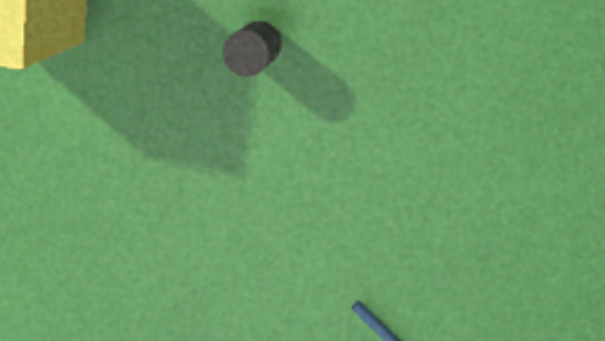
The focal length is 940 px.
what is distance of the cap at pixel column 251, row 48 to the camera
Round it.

0.3 meters

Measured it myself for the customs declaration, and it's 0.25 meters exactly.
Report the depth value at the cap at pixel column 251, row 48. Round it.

0.25 meters

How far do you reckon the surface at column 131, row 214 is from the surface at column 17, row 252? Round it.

0.04 meters

